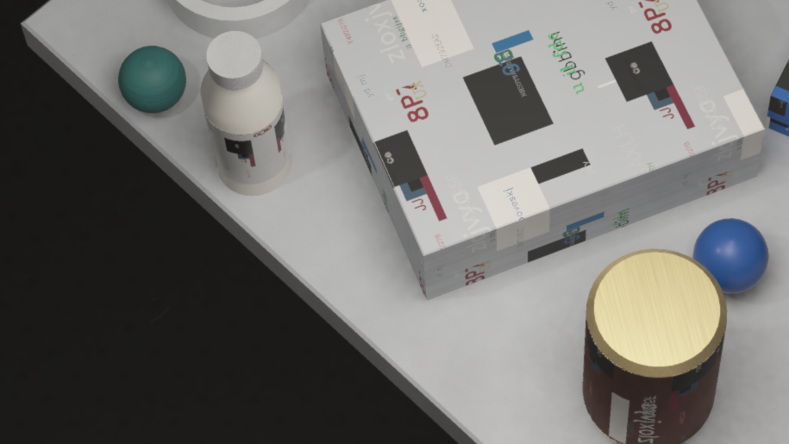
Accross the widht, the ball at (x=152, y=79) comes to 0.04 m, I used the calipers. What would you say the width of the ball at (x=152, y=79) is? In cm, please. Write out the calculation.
Physical size = 4.0 cm (from the question)
So the width is 4.0 cm.
